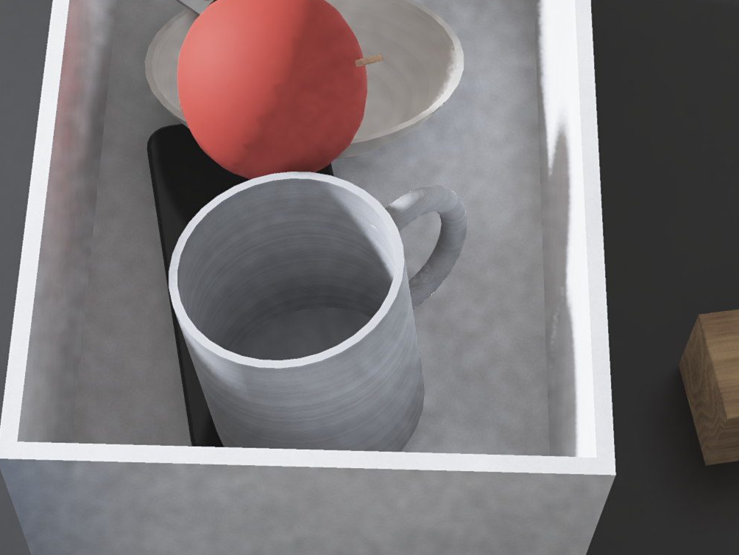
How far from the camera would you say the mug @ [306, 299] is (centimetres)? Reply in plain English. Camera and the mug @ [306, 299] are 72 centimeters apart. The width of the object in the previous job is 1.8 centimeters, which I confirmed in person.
No need to estimate: it's 72 centimeters.

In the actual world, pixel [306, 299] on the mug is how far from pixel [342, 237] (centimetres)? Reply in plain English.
Straight line: 4.8 centimeters.

